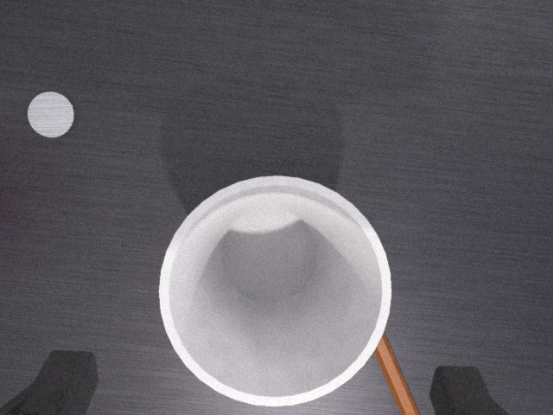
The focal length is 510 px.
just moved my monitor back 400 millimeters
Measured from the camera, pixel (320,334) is 200 millimeters away.
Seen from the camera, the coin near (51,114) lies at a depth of 244 millimeters.
